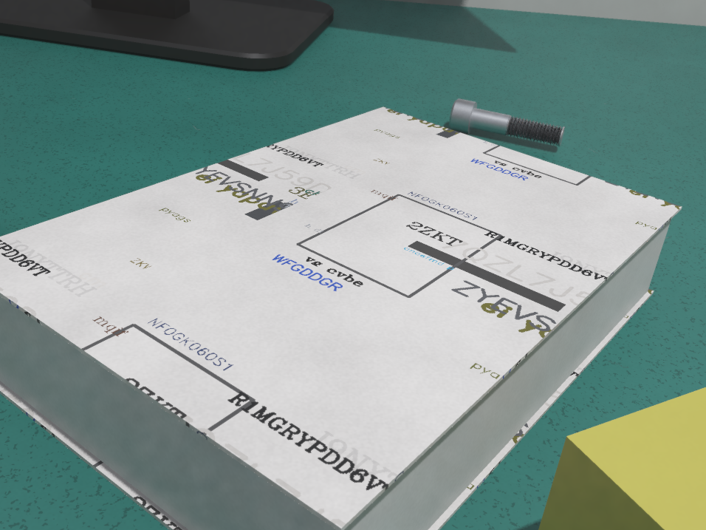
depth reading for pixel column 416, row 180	24.1 cm
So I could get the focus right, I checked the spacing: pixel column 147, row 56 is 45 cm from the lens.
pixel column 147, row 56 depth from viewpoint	45 cm
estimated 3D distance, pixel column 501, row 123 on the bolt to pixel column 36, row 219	21.7 cm
